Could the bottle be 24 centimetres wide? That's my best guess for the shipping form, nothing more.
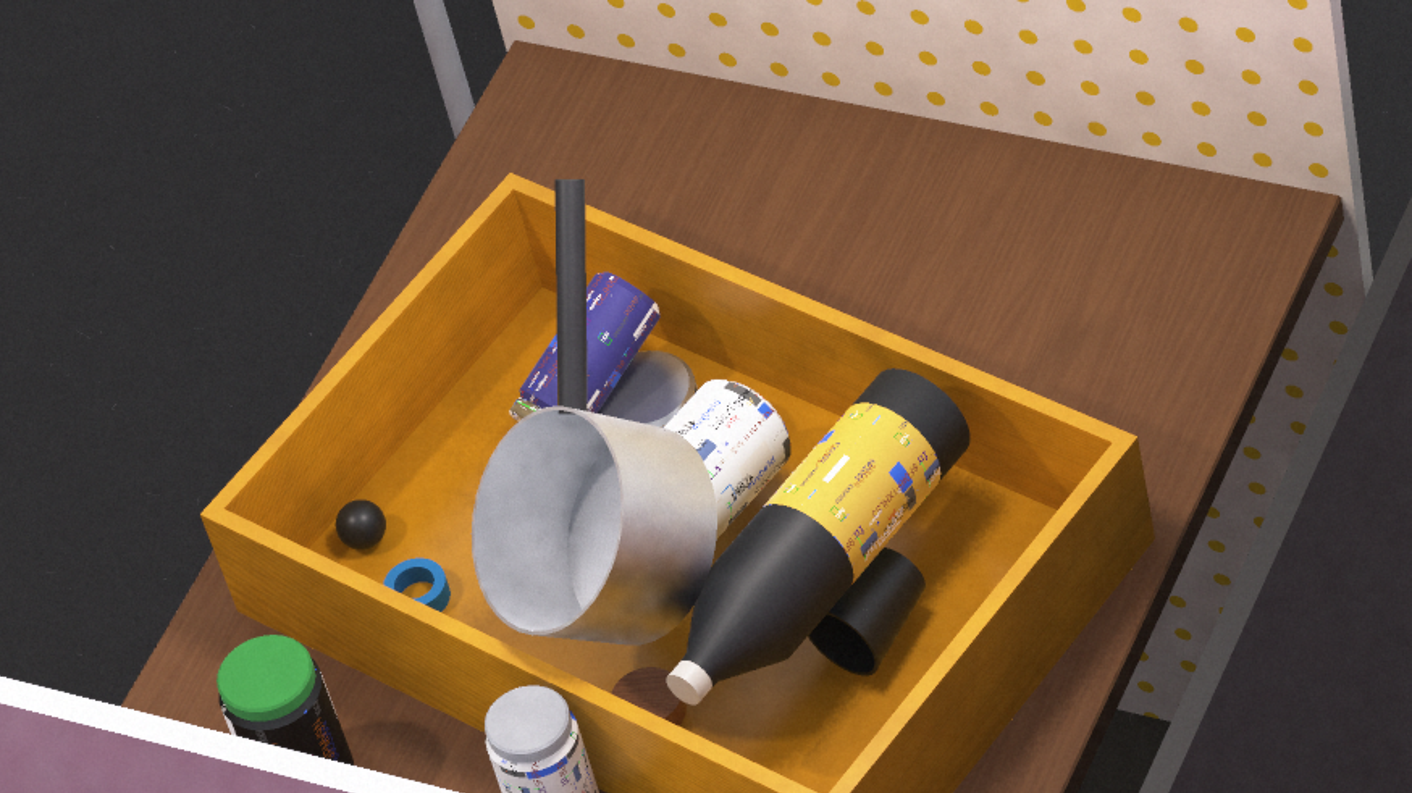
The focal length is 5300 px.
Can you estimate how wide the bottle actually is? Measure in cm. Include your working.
Distance from the camera ~ 392.4 cm
Edge pixels: (764, 504), (853, 581)
Apparent size = sqrt((853 - 764)**2 + (581 - 504)**2) = 118 px
Physical size = distance from the camera * apparent size / focal length = 392.4 * 118 / 5300 = 8.7 cm
